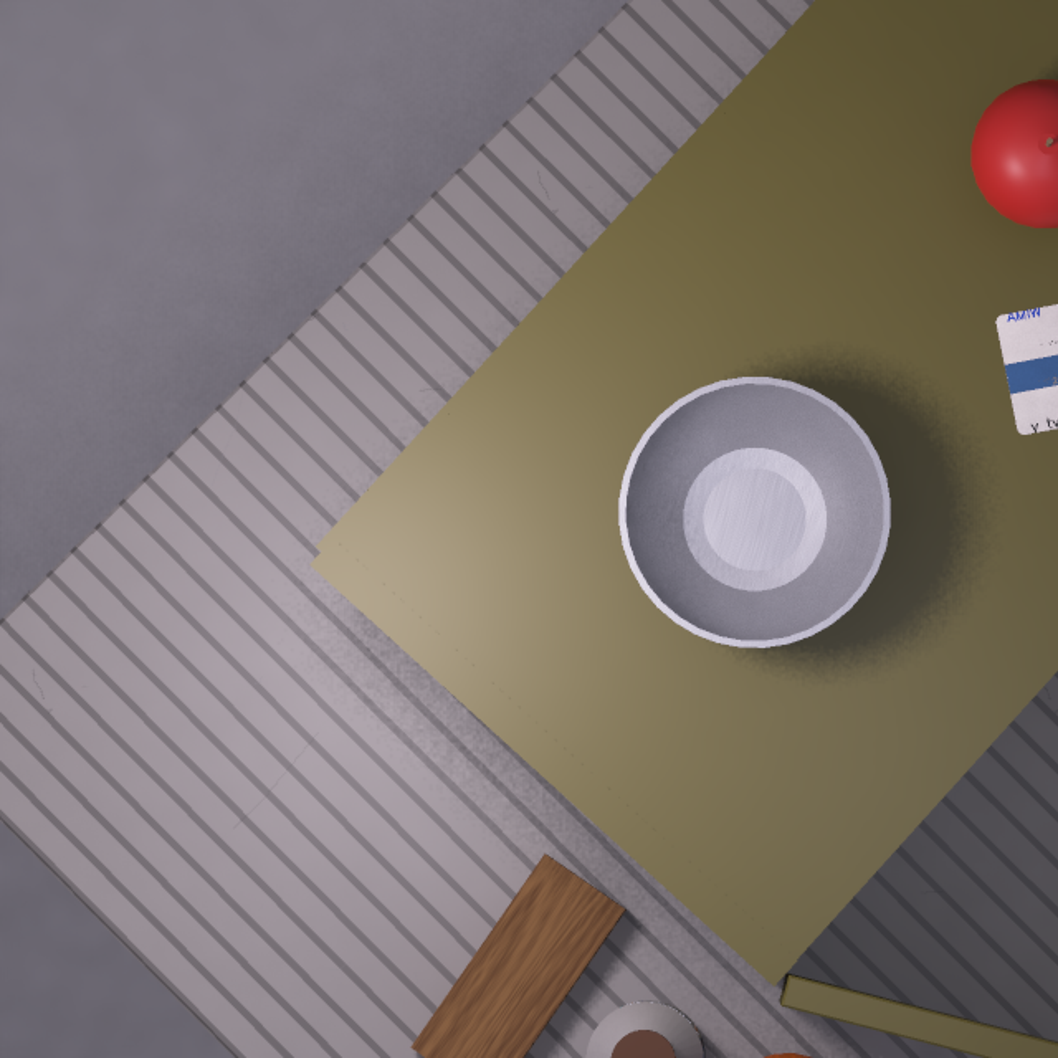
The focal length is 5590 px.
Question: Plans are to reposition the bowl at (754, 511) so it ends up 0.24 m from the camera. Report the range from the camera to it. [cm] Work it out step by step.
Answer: Physical size ≈ 11.7 cm
Edge pixels: (659, 417), (849, 607)
Size in pixels = √((849 − 659)² + (607 − 417)²) = 269 px
Depth = focal length × physical size / size in pixels = 5590 × 11.7 / 269 = 243.1 cm
